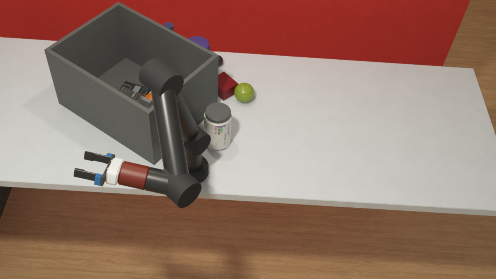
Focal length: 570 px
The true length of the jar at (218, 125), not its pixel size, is 0.15 m.
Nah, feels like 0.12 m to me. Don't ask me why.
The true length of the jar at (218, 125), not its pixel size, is 0.15 m.
